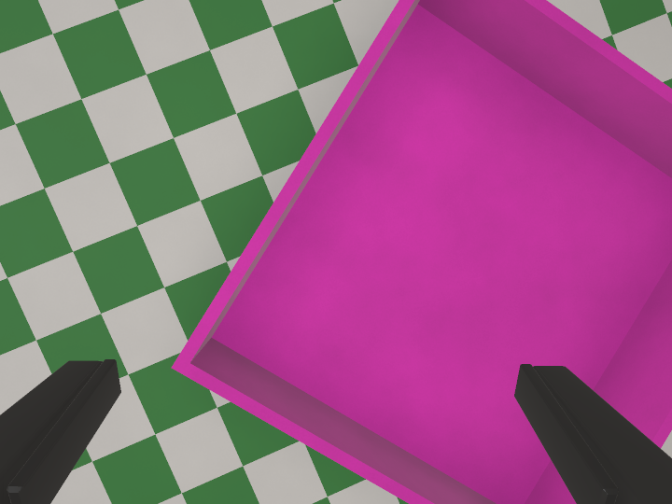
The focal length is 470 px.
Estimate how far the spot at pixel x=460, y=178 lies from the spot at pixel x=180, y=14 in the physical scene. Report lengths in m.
About 0.173 metres.
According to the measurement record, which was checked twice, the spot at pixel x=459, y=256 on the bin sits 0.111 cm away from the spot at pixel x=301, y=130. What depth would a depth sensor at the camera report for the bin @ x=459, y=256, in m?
About 0.263 metres.
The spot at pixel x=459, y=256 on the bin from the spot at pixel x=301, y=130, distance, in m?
0.111 cm can't be right. It looks like about 0.111 metres.
